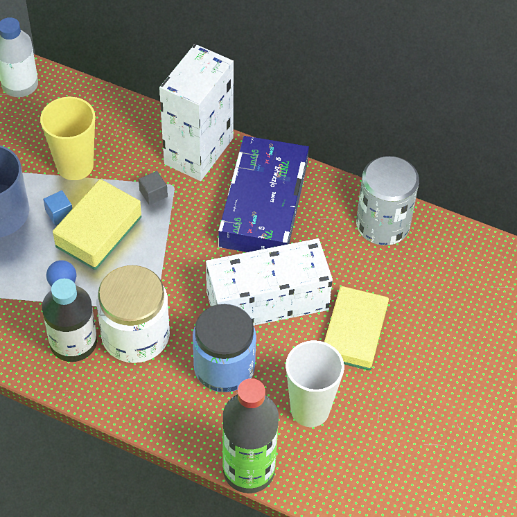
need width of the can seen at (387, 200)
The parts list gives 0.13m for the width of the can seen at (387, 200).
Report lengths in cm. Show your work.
Real size = 13.0 cm, as given
So the width is 13.0 cm.
